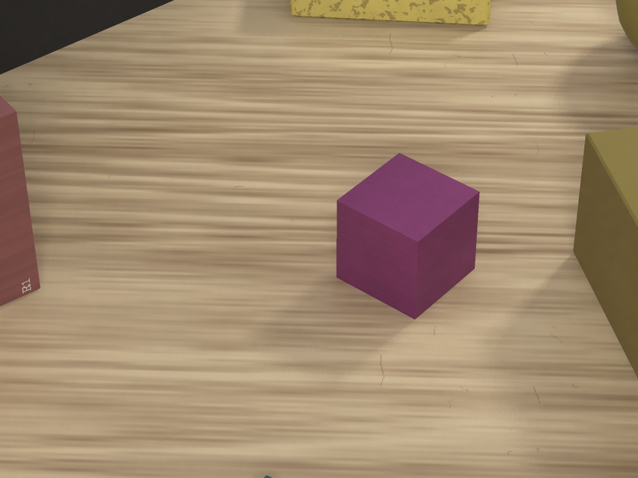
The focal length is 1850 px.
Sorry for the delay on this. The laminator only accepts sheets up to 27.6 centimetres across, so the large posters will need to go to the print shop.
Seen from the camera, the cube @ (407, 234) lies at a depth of 63.1 centimetres.
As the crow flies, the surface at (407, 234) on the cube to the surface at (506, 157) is 10.6 centimetres.
